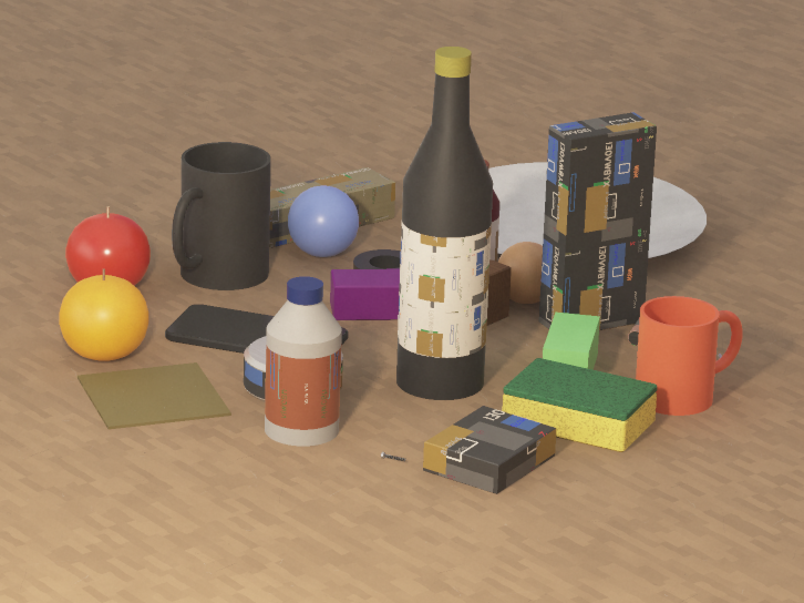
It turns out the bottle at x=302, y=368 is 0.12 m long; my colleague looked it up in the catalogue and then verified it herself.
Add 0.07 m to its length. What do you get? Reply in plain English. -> That would be 0.19 m.
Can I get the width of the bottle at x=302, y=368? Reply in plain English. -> 0.05 m
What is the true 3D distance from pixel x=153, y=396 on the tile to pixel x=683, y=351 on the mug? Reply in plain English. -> I get 0.39 m.
